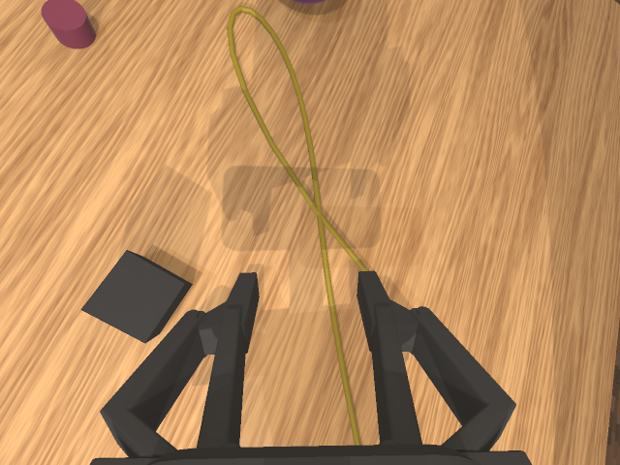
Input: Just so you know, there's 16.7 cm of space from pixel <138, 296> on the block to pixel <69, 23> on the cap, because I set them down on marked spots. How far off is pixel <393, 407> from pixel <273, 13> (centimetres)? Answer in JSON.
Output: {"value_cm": 26.8}
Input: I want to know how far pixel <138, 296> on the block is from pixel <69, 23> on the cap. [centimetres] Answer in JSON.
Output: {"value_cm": 16.7}
